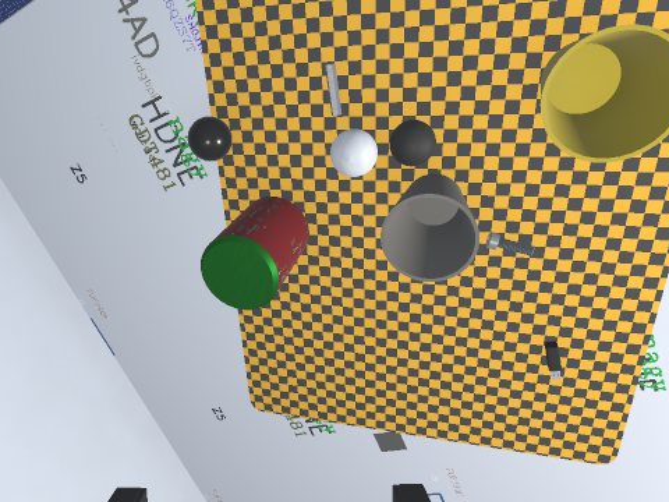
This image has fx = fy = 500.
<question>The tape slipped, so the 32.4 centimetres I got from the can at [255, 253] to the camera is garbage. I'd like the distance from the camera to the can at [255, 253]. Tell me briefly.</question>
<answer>41.5 centimetres.</answer>
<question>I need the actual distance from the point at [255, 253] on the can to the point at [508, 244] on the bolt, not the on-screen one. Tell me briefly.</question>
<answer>Approximately 23.2 centimetres.</answer>
